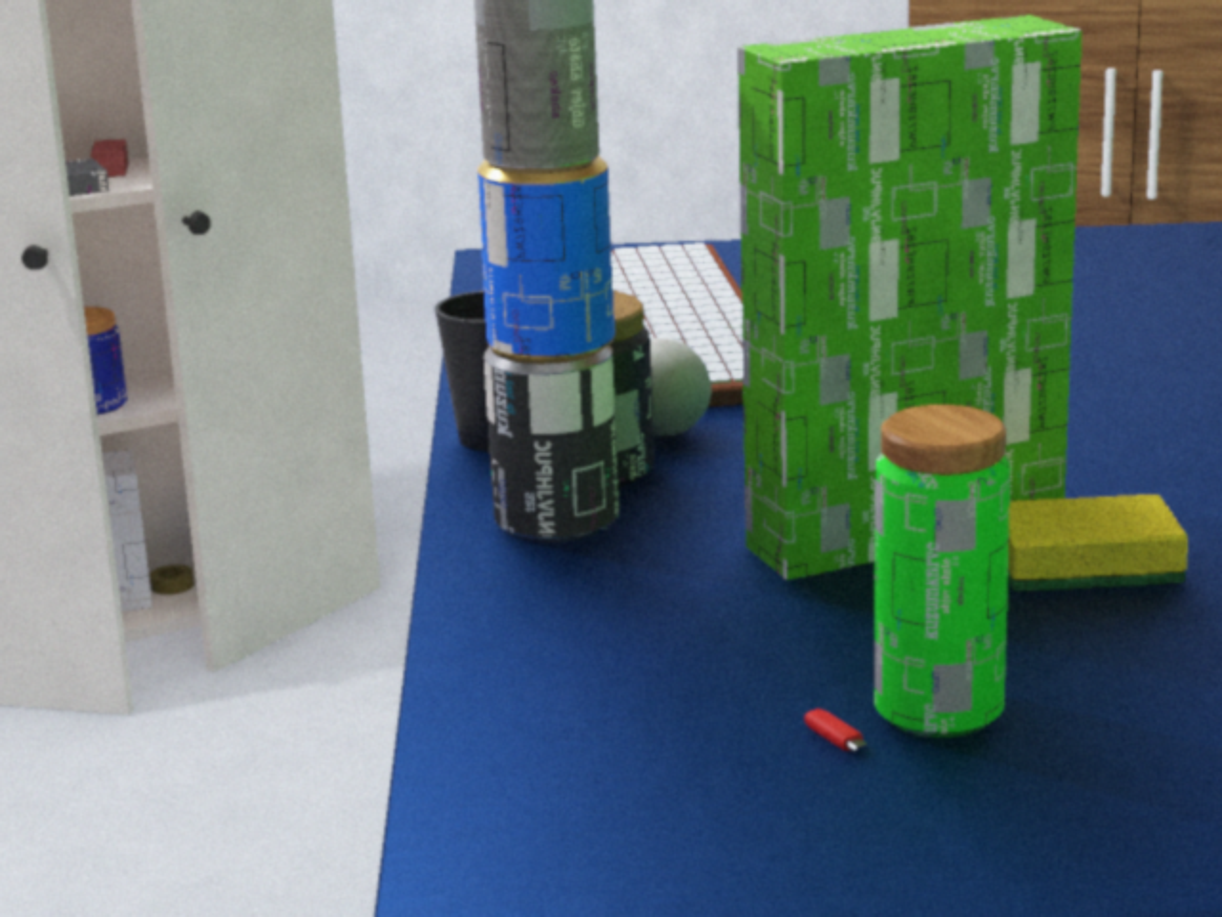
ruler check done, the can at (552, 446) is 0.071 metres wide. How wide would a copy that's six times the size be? 0.426 metres
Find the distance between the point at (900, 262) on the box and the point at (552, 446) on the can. Roughly 0.231 metres
